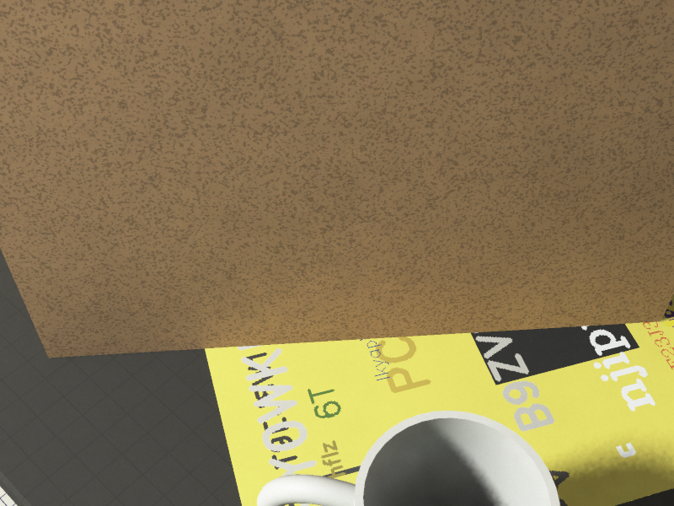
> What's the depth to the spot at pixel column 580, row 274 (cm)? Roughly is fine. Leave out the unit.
40
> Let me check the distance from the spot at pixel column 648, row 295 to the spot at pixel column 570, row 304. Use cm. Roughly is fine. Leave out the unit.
4
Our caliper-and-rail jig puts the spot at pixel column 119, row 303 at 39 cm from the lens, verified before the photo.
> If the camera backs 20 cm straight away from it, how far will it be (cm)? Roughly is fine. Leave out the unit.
59
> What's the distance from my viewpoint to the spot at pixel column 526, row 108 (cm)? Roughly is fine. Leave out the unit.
32
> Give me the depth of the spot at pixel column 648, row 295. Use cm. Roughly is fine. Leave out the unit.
42
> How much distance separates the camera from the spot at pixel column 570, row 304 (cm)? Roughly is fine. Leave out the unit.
42
